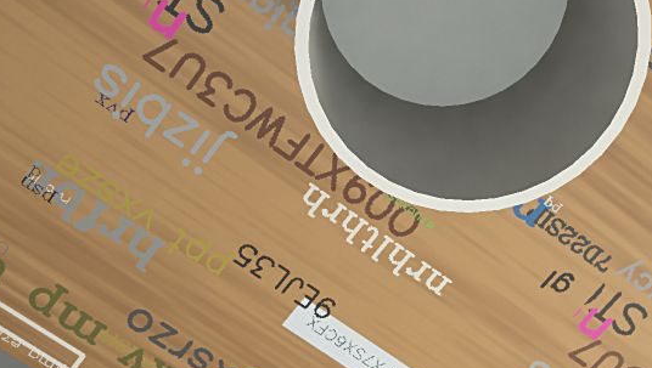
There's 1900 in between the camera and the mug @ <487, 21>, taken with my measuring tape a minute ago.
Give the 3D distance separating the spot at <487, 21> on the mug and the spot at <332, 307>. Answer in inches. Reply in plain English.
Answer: About 4.2 in.
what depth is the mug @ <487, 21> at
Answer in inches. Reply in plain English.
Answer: It looks closer to 11.7 in, so I'd double-check that 1900 in.
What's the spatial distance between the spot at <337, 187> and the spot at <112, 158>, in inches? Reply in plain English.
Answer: Just about 2.8 in.
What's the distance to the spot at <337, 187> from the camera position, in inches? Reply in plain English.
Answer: Roughly 12.7 in.
